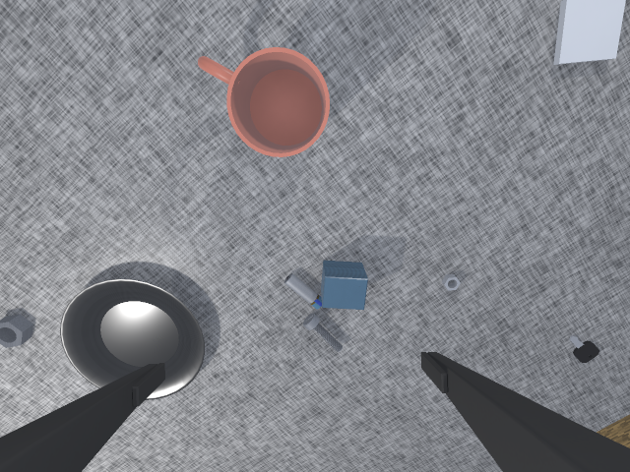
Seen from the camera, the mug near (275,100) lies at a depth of 335 millimetres.
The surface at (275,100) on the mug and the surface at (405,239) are 200 millimetres apart.
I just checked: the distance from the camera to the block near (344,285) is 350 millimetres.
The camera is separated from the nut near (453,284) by 398 millimetres.
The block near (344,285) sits 350 millimetres from the camera.
